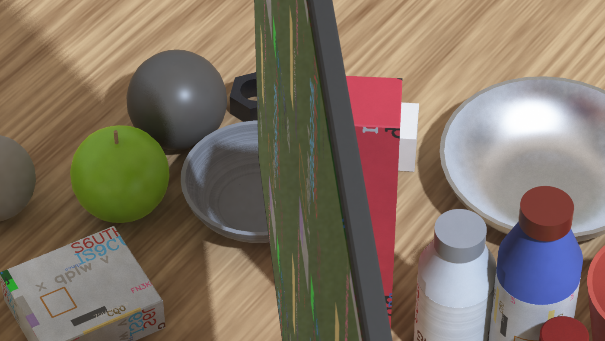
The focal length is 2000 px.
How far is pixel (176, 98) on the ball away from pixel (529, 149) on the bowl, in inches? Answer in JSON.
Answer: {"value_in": 9.4}
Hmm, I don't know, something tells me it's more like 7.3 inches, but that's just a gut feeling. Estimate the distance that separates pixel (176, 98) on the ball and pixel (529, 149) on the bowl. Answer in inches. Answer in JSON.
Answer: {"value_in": 9.4}
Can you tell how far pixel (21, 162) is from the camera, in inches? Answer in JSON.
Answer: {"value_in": 50}
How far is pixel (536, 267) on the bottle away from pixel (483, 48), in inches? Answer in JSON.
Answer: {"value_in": 12.4}
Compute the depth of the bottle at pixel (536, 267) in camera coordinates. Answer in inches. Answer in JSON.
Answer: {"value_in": 44.3}
